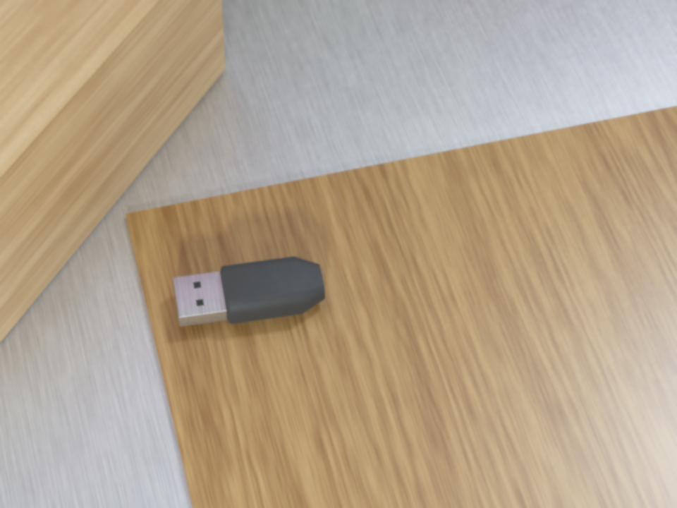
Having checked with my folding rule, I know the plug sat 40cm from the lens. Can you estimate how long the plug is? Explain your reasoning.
Depth = 40.0 cm, as given
Endpoints: (176, 302), (323, 281)
Size in the image = √((323 − 176)² + (302 − 281)²) = 148 px
Focal length ≈ 1440 px
Real size = depth × size in the image ÷ focal length = 40.0 × 148 ÷ 1440 = 4.1 cm
